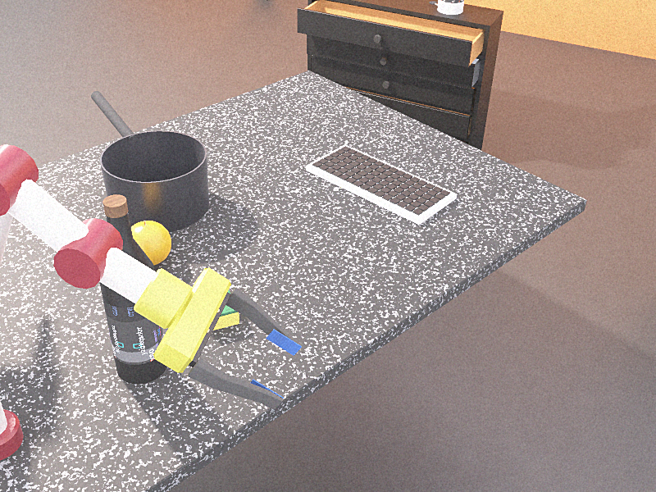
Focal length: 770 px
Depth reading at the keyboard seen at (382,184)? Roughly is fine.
160 cm
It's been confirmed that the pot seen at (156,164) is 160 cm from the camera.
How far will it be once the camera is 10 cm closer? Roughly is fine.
150 cm
